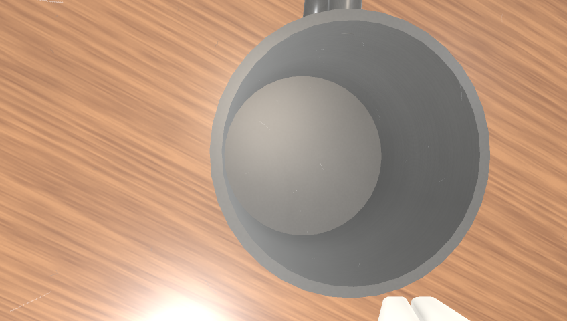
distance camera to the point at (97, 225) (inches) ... 7
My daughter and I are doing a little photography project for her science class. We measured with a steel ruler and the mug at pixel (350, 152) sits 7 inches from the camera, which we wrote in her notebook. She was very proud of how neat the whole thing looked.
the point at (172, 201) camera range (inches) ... 7
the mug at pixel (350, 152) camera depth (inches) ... 7
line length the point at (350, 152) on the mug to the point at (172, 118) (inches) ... 3
